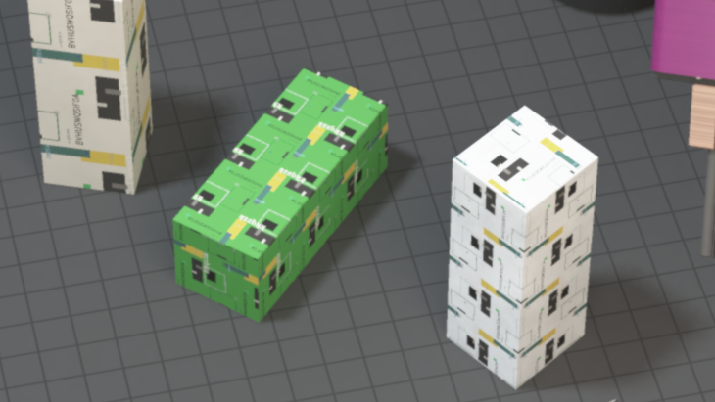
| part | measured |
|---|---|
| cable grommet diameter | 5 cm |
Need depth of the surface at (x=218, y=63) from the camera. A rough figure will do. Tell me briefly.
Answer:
Around 282 cm.
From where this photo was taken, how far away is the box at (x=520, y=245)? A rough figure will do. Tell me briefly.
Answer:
About 249 cm.
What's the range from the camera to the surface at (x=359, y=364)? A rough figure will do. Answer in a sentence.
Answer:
Its depth is about 262 cm.
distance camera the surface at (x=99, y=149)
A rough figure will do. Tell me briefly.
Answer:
Estimated at 270 cm.
